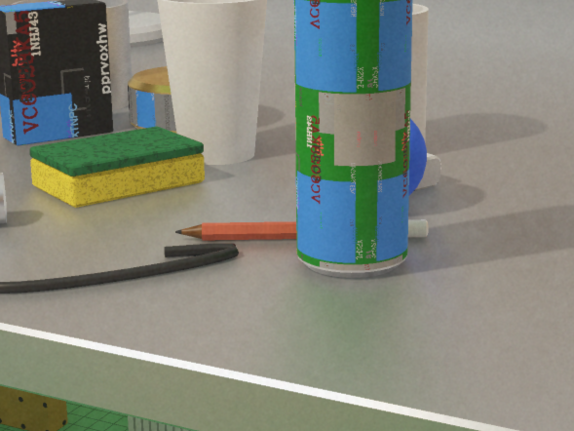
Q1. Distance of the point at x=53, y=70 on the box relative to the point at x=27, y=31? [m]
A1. 0.031 metres

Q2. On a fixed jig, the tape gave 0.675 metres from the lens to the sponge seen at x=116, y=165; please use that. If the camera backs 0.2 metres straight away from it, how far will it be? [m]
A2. 0.875 metres

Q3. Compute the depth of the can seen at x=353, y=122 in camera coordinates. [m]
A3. 0.531 metres

